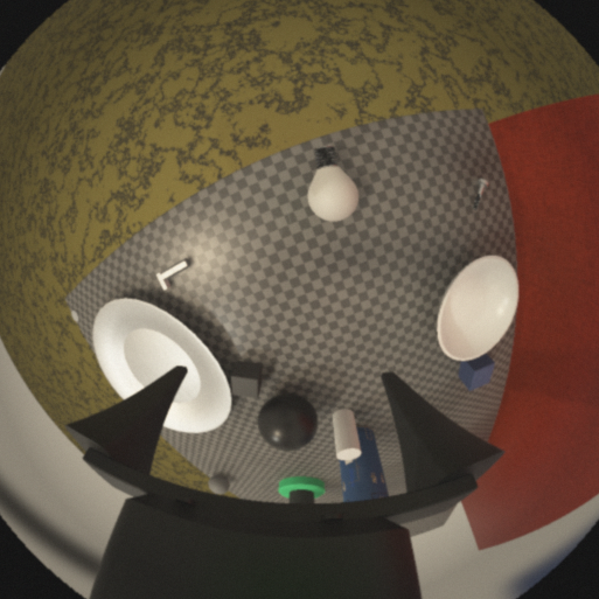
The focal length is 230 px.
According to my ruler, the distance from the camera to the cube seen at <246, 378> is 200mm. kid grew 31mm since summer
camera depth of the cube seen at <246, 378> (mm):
200
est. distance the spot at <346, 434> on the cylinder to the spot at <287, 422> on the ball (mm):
71
